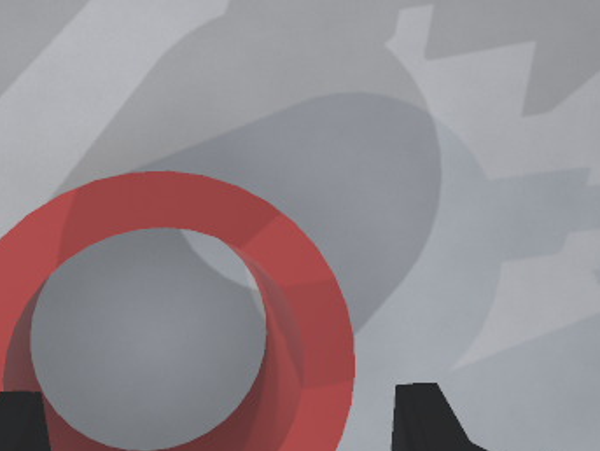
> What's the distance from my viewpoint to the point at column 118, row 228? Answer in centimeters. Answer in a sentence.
It's 16 centimetres away.
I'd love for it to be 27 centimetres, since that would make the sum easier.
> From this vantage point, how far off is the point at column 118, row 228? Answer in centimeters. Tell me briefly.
Approximately 16 centimetres.
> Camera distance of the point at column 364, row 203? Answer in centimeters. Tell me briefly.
Roughly 23 centimetres.
